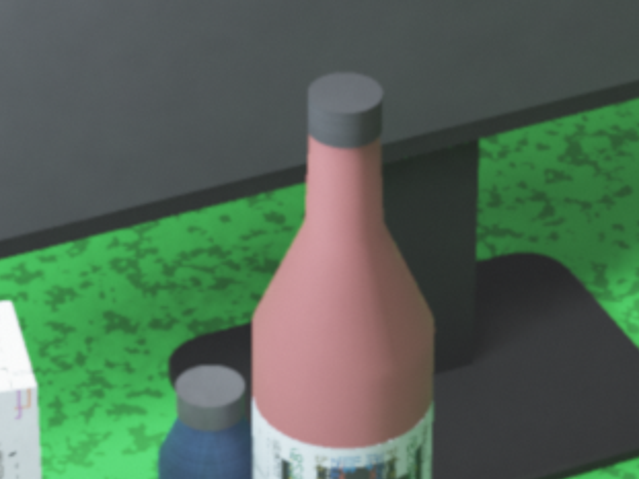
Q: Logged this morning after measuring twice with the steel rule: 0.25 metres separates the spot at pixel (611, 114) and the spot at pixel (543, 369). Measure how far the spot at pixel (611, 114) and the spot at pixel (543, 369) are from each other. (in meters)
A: I get 0.25 metres.
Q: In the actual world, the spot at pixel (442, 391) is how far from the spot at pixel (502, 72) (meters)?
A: 0.18 metres
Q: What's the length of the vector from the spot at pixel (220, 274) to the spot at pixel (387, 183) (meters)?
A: I get 0.19 metres.
